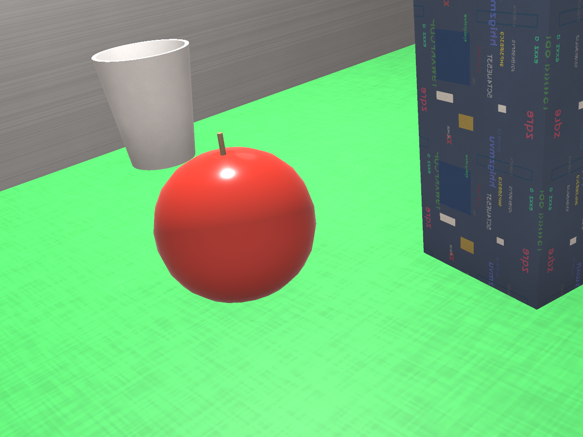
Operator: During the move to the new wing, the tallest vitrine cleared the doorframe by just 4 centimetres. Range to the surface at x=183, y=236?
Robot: 28.5 centimetres
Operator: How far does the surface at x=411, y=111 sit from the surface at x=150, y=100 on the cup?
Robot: 21.7 centimetres
